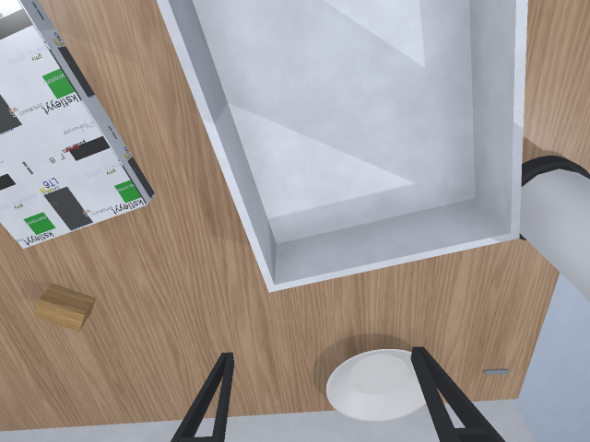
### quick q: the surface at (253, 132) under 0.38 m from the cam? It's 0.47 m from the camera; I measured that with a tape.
No.

